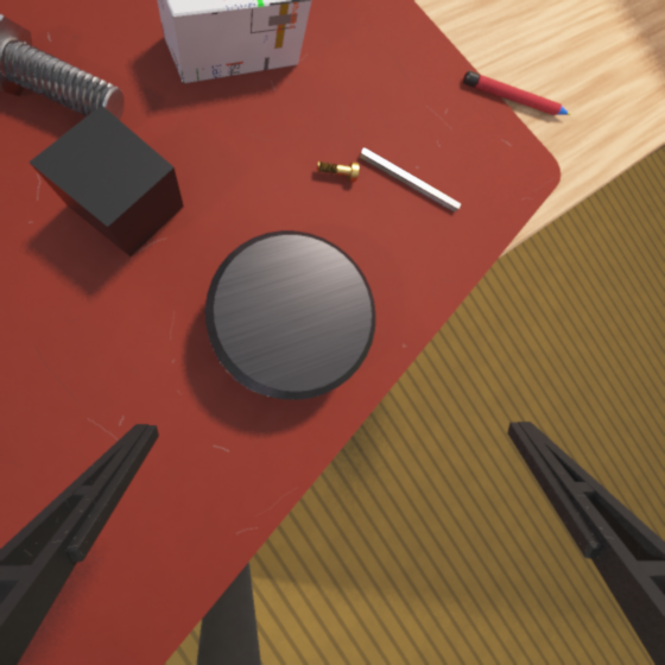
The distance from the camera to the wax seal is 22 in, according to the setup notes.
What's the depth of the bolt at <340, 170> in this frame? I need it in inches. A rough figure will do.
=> About 9 in.
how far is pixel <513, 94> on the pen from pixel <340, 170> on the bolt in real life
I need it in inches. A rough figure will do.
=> Looks like 6 in.
